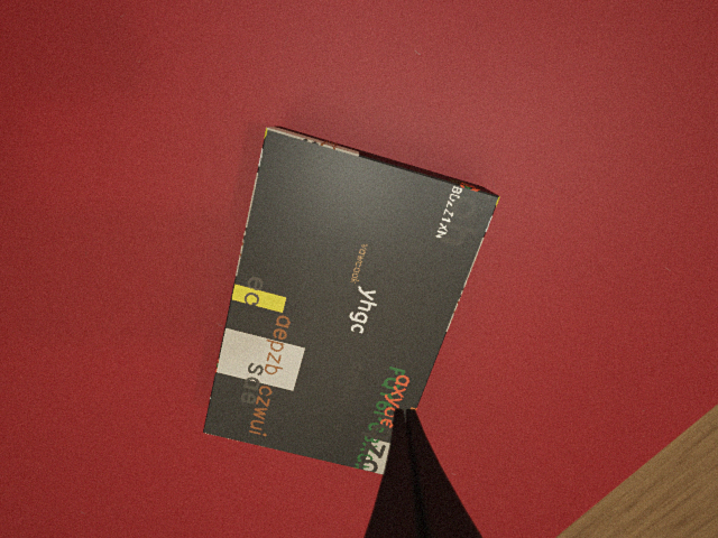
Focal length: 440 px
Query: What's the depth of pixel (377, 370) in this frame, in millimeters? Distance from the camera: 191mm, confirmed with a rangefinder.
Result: 191mm.
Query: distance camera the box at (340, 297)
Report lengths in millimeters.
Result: 180mm.
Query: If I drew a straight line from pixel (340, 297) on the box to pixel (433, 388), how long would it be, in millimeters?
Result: 81mm.
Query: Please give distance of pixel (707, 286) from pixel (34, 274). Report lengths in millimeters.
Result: 315mm.
